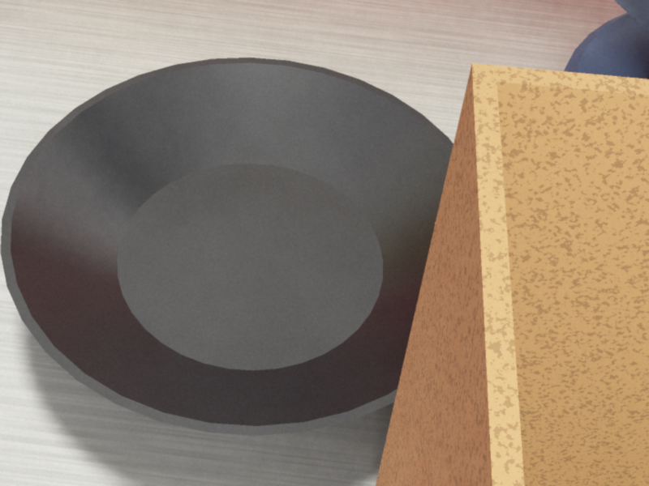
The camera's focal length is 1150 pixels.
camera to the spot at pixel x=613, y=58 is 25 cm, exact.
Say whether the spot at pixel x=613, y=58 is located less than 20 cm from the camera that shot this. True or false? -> False.
